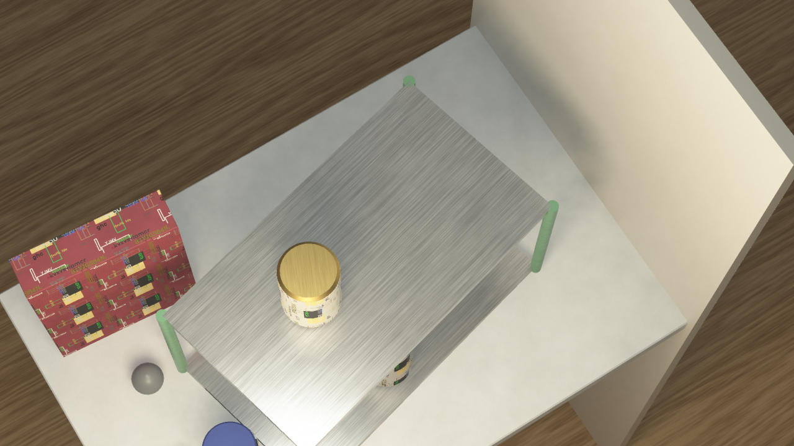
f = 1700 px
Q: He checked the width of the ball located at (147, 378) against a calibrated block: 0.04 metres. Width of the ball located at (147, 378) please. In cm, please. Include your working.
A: Real span = 4.0 cm (given)
There's nothing to calculate: the width is 4.0 cm.
